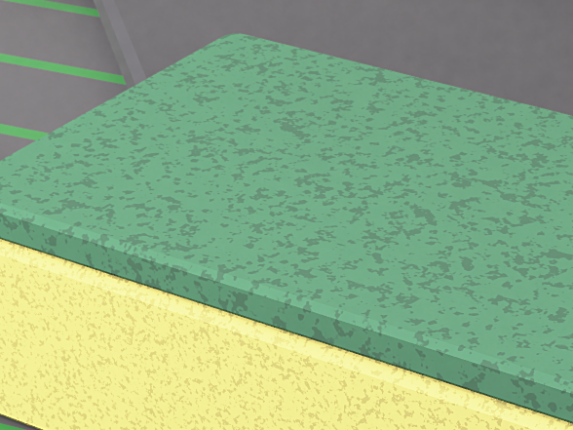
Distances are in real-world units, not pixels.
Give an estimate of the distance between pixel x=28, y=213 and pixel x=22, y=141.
11.3 centimeters.
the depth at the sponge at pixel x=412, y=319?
25.6 centimeters.
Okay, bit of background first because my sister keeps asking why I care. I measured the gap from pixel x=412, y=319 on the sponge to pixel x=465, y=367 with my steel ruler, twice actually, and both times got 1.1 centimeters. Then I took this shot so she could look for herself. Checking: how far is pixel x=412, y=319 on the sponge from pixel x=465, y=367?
1.1 centimeters.
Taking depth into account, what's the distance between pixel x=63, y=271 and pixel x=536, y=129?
7.9 centimeters.
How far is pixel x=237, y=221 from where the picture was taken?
28.6 centimeters.
